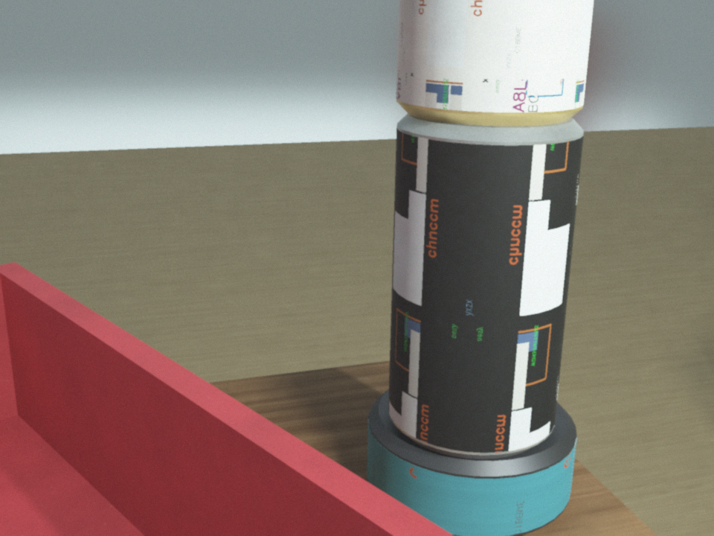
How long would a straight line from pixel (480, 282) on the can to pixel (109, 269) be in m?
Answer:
Close to 2.435 metres.
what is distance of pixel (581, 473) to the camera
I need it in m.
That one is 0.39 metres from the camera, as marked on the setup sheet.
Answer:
That's given as 0.39 metres.
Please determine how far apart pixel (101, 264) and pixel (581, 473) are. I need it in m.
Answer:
2.599 metres
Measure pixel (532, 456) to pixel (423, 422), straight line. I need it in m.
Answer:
Straight line: 0.046 metres.
